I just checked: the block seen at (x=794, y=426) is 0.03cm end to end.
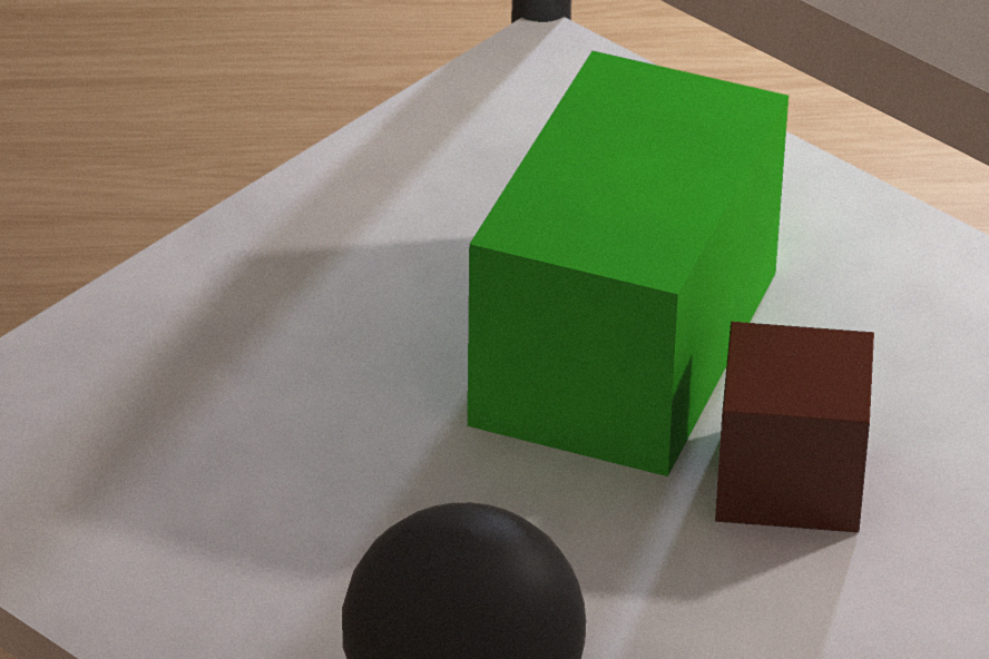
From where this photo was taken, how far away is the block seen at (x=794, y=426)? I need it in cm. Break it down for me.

0.03cm can't be right, so I'll go by the picture.
Actual size ≈ 5.1 cm
Endpoints: (787, 527), (802, 326)
Size in pixels = √((802 − 787)² + (527 − 326)²) = 202 px
Focal length ≈ 4000 px
Distance from the camera = focal length × actual size / size in pixels = 4000 × 5.1 / 202 = 101.0 cm
